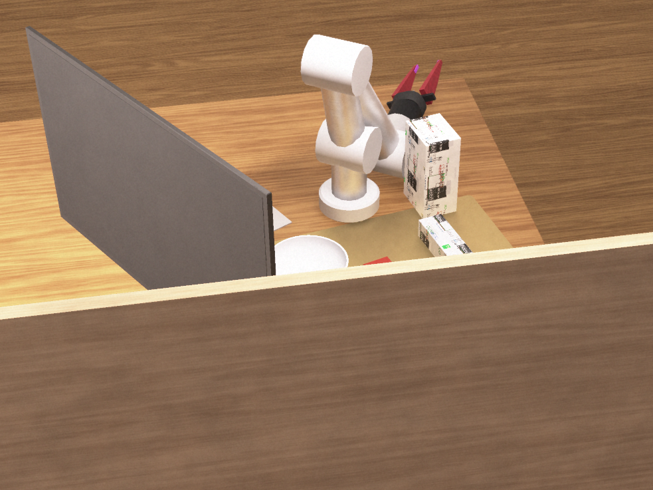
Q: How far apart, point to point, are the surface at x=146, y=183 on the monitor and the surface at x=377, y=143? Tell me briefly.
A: Just about 1.7 ft.
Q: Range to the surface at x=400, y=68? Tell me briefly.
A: Close to 13.7 ft.
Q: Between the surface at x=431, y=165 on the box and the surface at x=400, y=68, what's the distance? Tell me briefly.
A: About 7 ft apart.
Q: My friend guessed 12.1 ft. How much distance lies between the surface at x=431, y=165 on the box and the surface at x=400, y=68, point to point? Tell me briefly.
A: That's roughly 7 ft.
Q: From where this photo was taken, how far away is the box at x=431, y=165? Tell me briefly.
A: Depth: 6.9 ft.
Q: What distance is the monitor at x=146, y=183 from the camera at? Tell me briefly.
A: Depth: 5.7 ft.
